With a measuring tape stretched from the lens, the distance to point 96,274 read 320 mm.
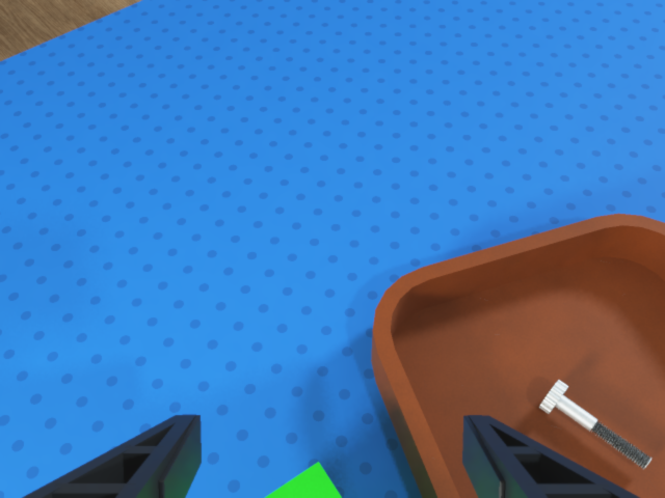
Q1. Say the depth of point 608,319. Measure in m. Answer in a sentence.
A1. The depth of point 608,319 is 0.291m.

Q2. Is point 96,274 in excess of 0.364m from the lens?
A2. No.

